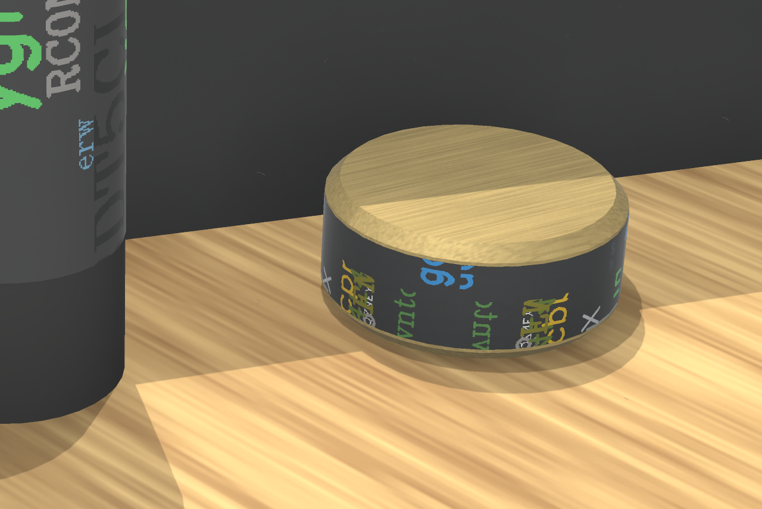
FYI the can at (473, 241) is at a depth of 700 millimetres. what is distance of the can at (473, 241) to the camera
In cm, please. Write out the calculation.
Depth = 70.0 cm (your figure)
Answer: 70.0 cm
